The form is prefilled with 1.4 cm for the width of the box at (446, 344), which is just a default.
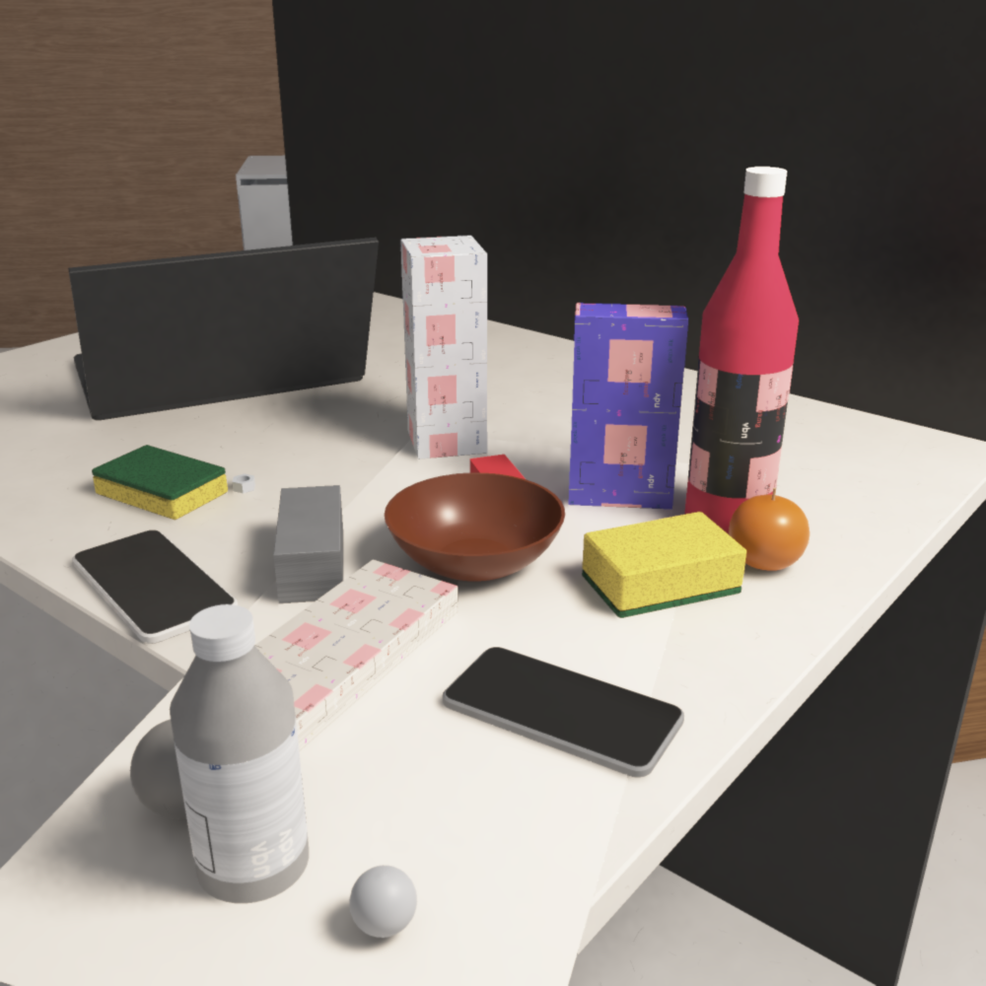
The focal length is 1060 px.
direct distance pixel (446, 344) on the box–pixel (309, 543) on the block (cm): 28.5
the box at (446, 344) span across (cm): 7.9
